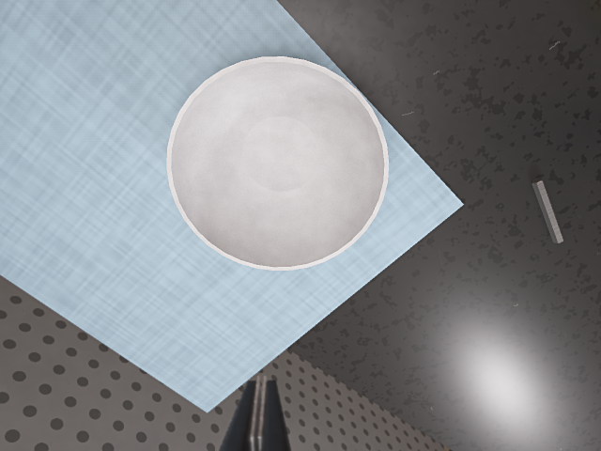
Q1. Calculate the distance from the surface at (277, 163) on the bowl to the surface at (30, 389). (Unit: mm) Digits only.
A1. 521

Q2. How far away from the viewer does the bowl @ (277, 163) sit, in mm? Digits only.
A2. 343

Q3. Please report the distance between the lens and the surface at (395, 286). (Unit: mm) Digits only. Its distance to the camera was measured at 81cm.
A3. 810

